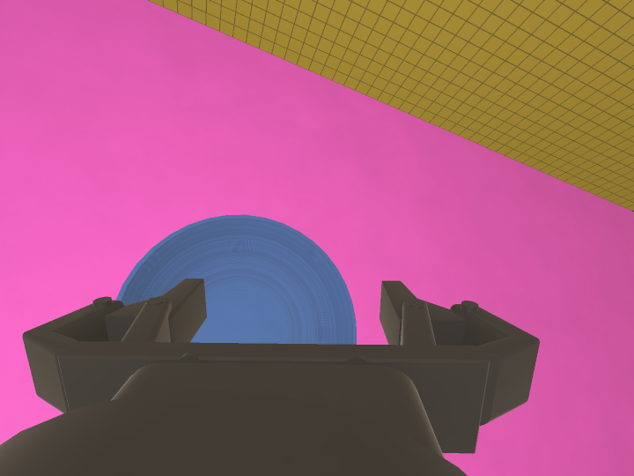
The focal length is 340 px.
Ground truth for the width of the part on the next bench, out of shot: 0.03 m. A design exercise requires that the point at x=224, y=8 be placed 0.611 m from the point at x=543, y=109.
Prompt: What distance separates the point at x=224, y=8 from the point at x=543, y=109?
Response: My estimate is 0.594 m.

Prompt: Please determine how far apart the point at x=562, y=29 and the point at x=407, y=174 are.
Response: roughly 0.346 m

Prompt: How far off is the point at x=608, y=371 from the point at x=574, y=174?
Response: Estimated: 0.507 m.

